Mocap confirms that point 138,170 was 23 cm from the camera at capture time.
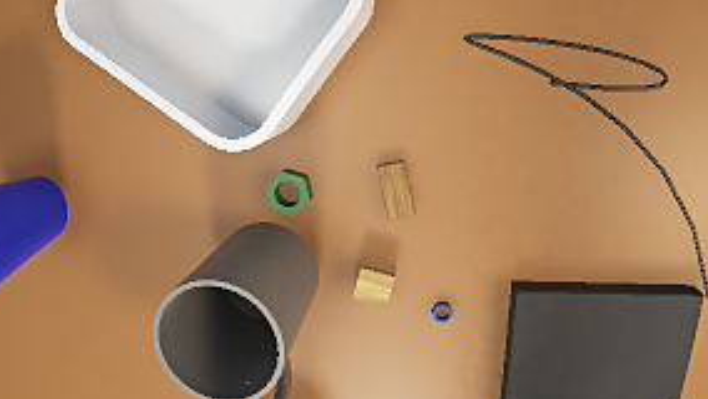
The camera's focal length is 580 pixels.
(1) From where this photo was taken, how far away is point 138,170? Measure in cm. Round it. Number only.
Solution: 23
